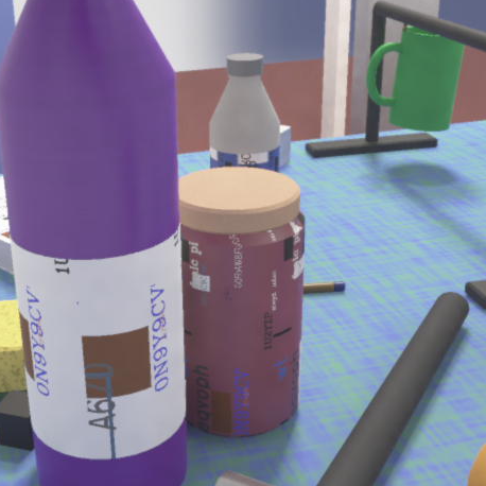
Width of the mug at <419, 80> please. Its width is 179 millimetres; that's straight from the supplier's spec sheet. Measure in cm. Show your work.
Real span = 17.9 cm, as given
Answer: 17.9 cm
